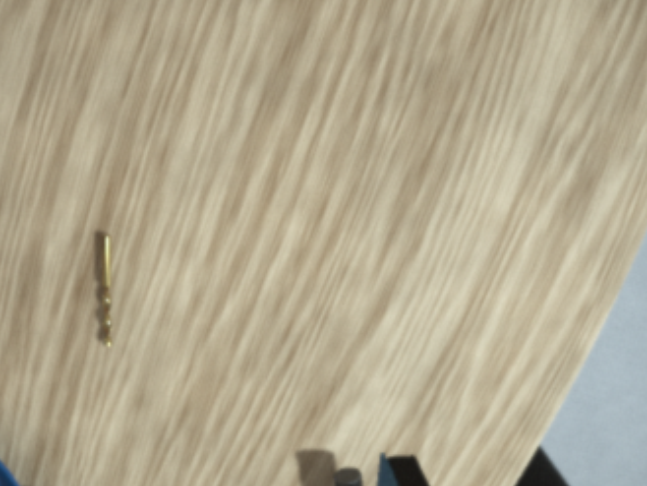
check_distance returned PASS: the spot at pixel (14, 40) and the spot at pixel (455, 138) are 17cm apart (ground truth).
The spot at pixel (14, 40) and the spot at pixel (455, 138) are 17cm apart.
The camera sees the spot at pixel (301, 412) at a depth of 26cm.
